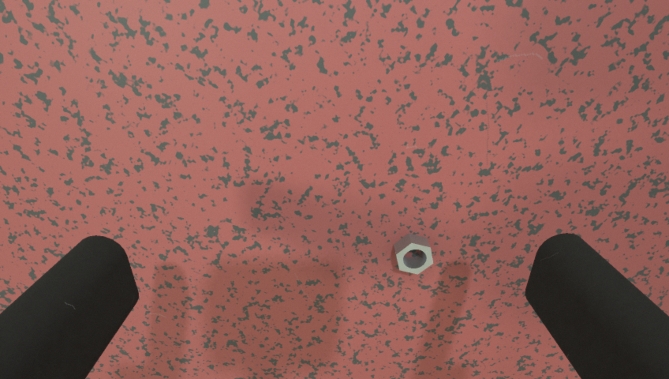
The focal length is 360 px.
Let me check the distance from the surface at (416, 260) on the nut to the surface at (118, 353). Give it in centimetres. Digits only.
14.2
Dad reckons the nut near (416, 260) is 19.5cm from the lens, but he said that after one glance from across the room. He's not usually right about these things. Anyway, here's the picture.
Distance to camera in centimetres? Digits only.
13.8
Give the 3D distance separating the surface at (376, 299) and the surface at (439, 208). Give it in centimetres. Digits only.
4.8
